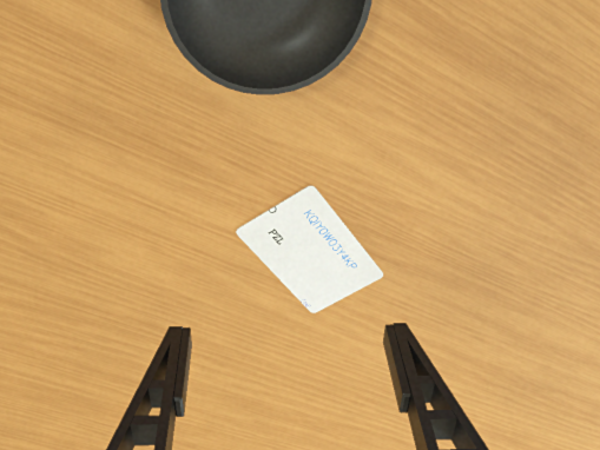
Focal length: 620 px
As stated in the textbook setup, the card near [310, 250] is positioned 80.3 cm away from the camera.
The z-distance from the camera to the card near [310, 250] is 80.3 cm.
